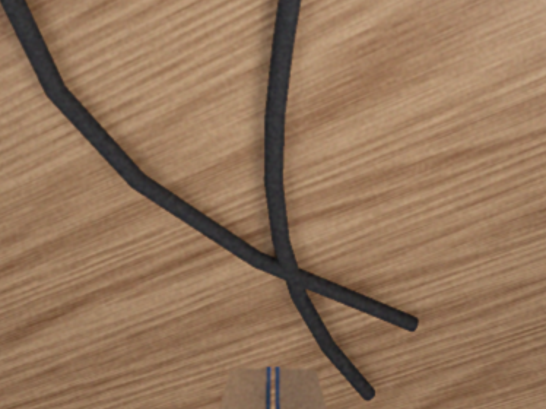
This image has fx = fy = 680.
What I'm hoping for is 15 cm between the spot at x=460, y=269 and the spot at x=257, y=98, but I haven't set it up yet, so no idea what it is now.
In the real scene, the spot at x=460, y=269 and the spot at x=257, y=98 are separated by 10.6 cm, point to point.
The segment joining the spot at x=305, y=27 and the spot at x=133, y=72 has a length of 5.3 cm.
